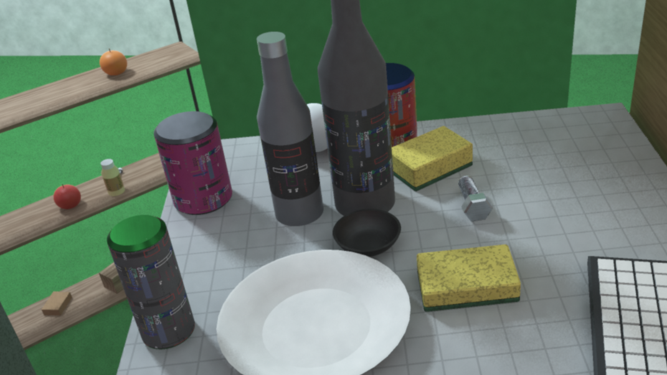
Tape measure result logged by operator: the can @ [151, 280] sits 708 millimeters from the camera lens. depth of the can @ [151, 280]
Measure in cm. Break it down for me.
Distance from the camera = 70.8 cm (from the question)
So the depth is 70.8 cm.
